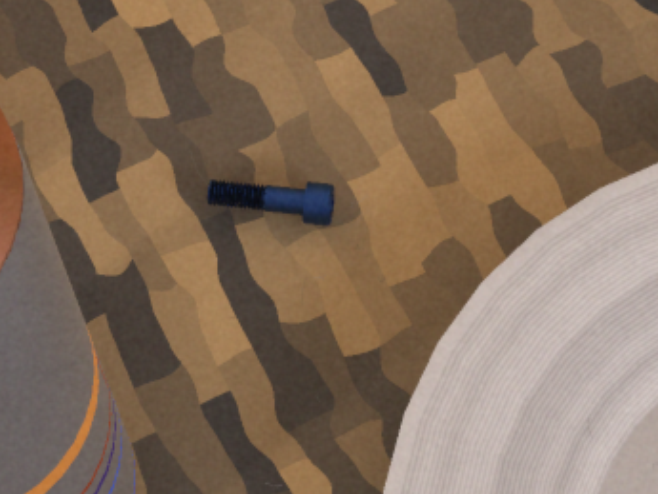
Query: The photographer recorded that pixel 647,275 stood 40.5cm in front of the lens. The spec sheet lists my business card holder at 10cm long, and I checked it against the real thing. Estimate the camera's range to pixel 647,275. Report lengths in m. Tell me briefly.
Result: Depth: 0.405 m.
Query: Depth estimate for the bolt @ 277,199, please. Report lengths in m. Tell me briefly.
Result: 0.423 m from the camera.
